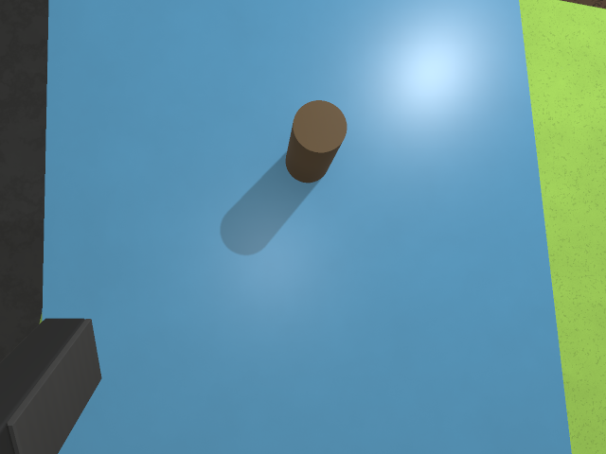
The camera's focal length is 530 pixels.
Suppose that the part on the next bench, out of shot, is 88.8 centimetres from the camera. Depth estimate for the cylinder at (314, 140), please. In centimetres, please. 31.7 cm
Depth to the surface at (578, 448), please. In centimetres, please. 38.3 cm
